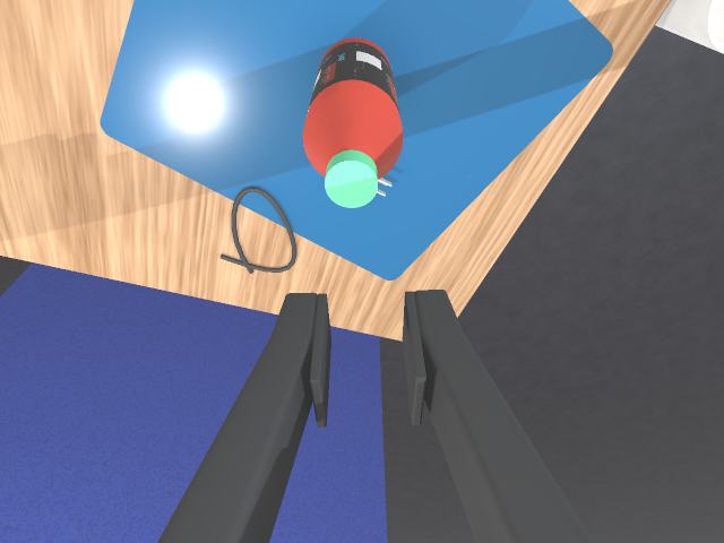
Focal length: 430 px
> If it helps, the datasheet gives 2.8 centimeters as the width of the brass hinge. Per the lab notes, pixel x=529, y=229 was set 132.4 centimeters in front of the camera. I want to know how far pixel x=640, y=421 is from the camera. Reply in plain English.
That's 204.9 centimeters.
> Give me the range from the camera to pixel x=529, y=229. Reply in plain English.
According to the information above, 132.4 centimeters.
